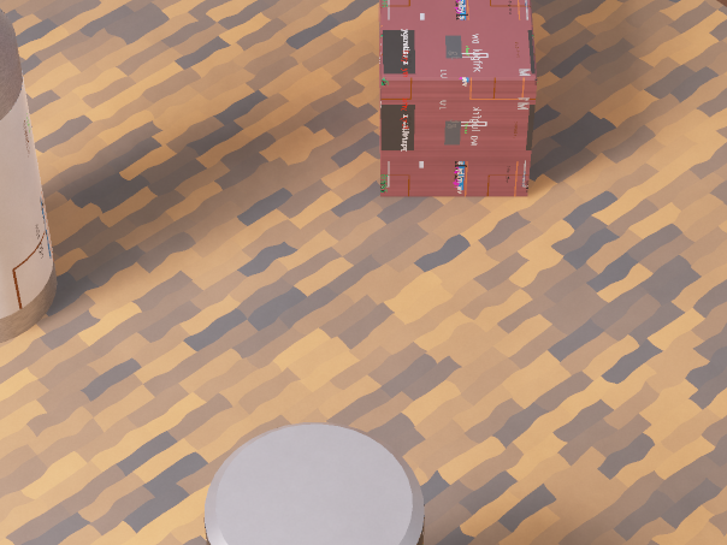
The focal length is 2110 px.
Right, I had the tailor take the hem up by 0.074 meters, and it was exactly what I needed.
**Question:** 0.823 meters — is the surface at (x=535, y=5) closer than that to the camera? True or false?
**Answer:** false

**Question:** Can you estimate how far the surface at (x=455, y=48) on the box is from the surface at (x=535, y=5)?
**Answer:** The vector from the surface at (x=455, y=48) on the box to the surface at (x=535, y=5) has a length of 0.14 meters.

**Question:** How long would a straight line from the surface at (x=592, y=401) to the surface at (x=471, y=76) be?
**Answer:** From the surface at (x=592, y=401) to the surface at (x=471, y=76) it is 0.147 meters.

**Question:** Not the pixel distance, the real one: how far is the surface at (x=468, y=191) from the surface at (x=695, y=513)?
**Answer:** The segment joining the surface at (x=468, y=191) and the surface at (x=695, y=513) has a length of 0.192 meters.

